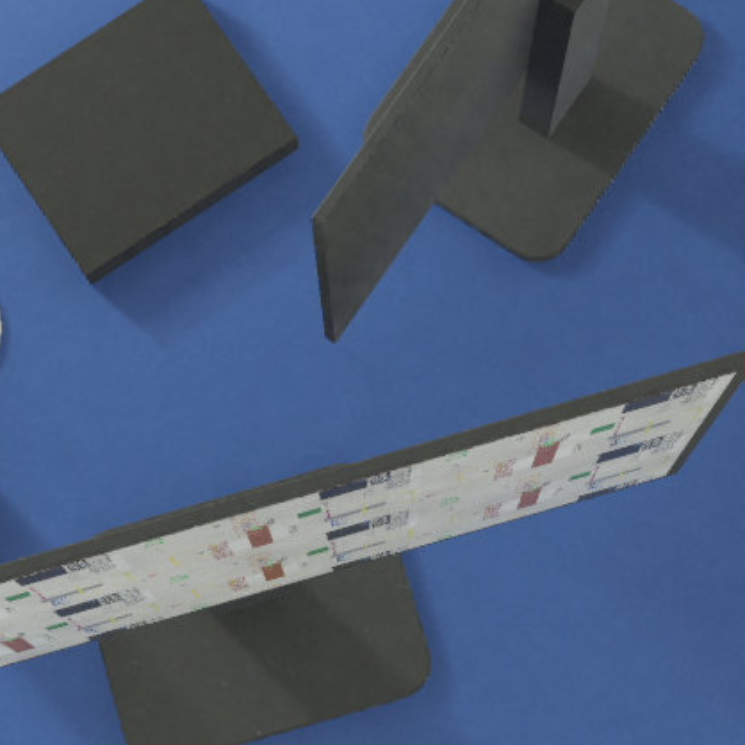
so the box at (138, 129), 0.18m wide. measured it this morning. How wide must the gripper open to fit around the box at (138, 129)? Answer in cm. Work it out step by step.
Actual size ≈ 18.0 cm (as stated)
There's nothing to calculate: the width is 18.0 cm.
